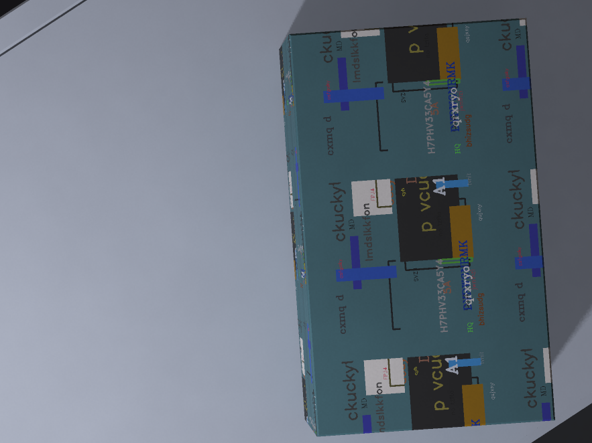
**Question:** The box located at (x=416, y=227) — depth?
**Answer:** ~708 millimetres

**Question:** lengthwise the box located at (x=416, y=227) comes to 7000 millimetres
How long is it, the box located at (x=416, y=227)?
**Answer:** Roughly 165 millimetres. The 7000 millimetres figure must have the wrong number or unit.

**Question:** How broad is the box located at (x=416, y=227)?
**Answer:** ~103 millimetres

